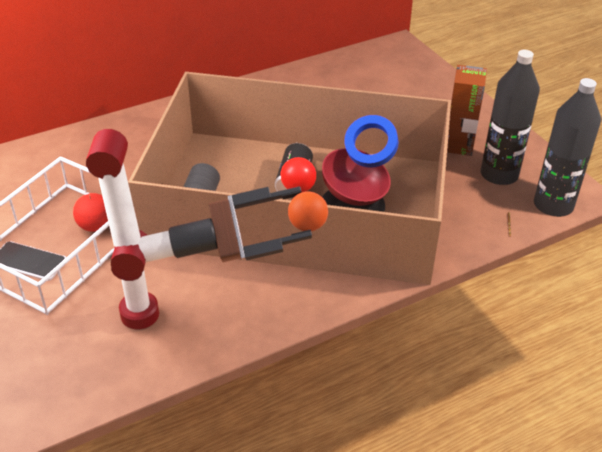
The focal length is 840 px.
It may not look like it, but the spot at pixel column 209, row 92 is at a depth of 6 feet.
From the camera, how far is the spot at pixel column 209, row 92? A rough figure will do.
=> 6 feet
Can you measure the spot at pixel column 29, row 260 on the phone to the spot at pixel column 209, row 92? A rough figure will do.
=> 2 feet
